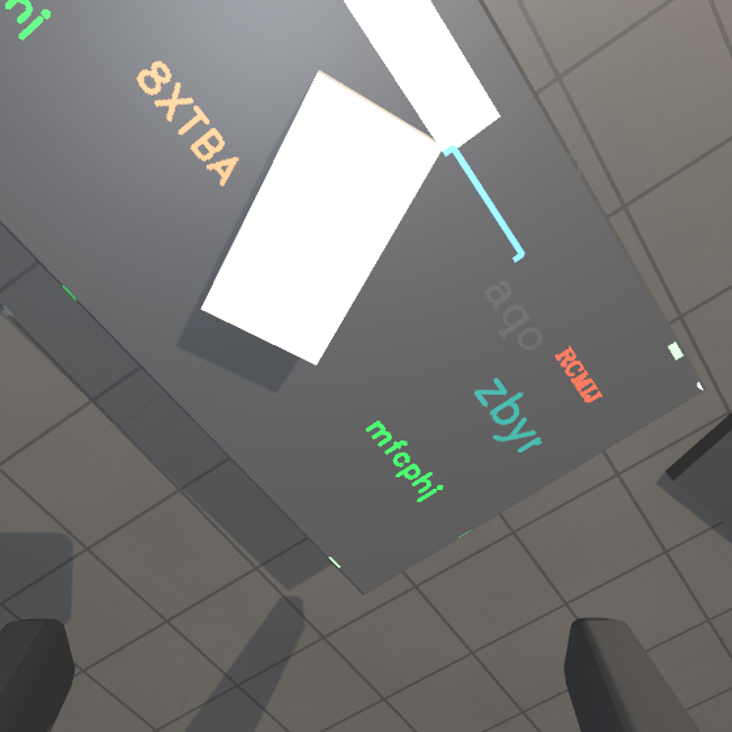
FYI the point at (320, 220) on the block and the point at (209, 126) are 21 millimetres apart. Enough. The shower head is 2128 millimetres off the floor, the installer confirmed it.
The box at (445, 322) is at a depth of 100 millimetres.
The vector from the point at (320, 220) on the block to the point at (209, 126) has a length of 21 millimetres.
